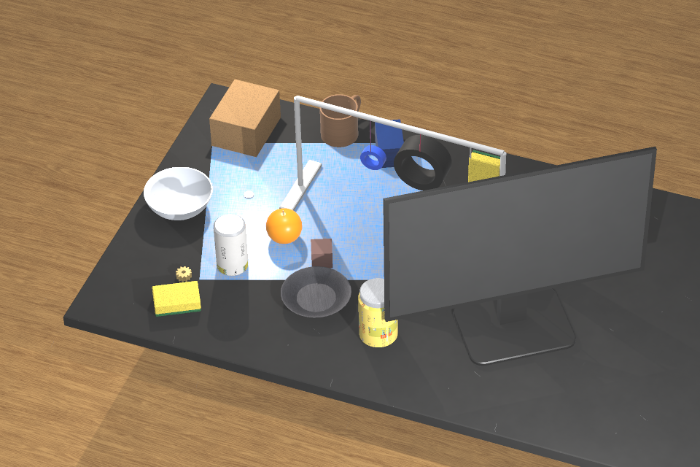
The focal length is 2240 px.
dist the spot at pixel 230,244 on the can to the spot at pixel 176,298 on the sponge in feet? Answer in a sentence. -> A straight line from the spot at pixel 230,244 on the can to the spot at pixel 176,298 on the sponge would be 0.5 feet long.
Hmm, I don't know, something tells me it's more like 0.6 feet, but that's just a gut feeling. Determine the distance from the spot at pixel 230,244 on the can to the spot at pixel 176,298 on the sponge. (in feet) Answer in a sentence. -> Between the spot at pixel 230,244 on the can and the spot at pixel 176,298 on the sponge, the distance is 0.5 feet.
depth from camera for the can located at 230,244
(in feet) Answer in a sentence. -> Measured from the camera, the can located at 230,244 is 15 feet away.
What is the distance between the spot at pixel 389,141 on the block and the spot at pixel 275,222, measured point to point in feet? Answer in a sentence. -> From the spot at pixel 389,141 on the block to the spot at pixel 275,222 it is 1.1 feet.
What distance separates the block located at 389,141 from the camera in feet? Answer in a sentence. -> The camera sees the block located at 389,141 at a depth of 15.9 feet.
